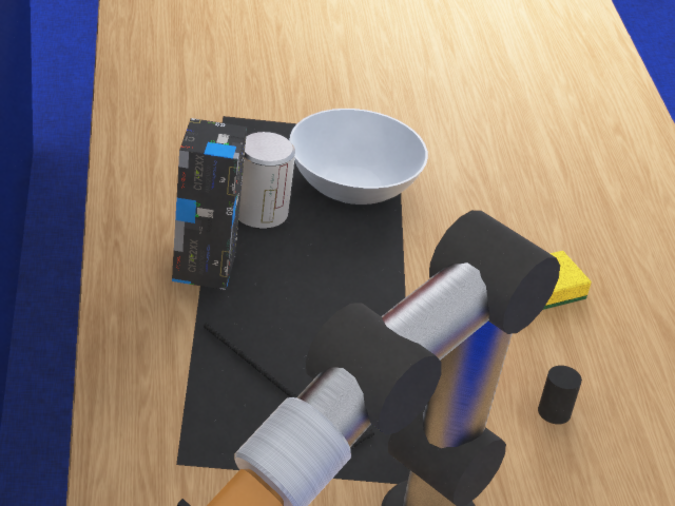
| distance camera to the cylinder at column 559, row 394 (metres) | 1.6 |
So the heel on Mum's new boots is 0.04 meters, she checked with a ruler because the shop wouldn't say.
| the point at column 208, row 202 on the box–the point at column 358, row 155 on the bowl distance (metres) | 0.38 |
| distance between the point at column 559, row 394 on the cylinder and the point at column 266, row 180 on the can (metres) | 0.47 |
